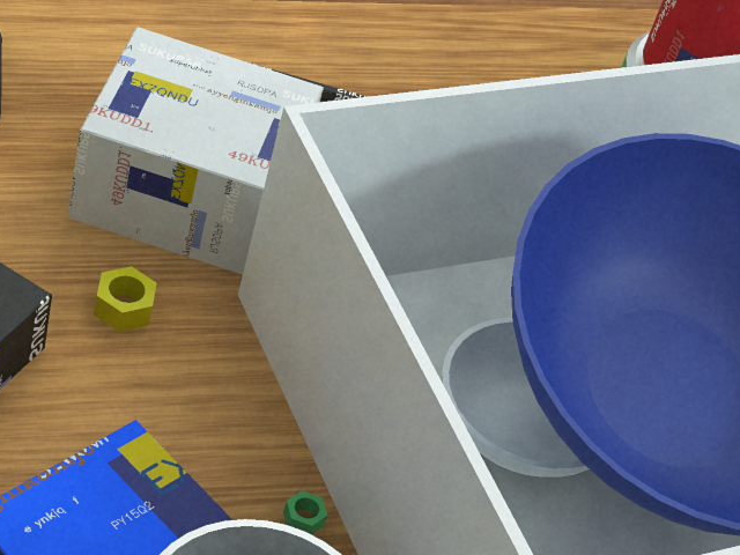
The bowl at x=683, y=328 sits 883 mm from the camera.
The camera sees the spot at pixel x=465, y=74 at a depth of 1048 mm.
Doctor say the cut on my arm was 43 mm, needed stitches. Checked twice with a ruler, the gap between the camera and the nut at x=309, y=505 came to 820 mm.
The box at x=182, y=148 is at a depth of 876 mm.
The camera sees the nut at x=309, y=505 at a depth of 820 mm.
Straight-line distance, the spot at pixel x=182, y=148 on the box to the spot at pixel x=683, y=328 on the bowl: 248 mm.
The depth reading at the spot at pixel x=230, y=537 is 714 mm.
